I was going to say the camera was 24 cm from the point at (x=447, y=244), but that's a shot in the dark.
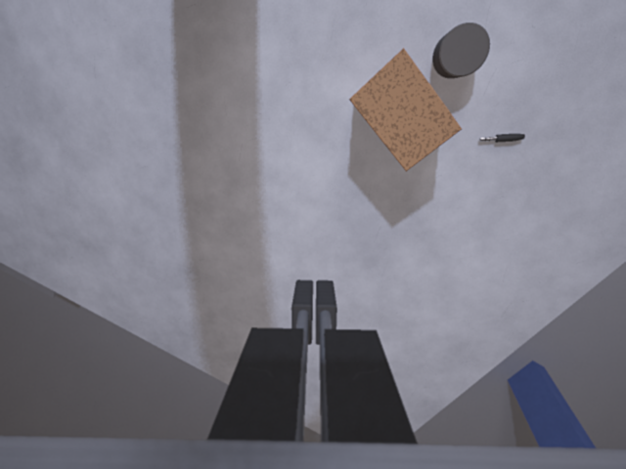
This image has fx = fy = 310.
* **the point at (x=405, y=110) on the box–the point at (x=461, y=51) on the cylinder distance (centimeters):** 7.1
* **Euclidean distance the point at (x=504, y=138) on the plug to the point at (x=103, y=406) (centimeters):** 270.6
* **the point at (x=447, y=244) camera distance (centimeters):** 33.3
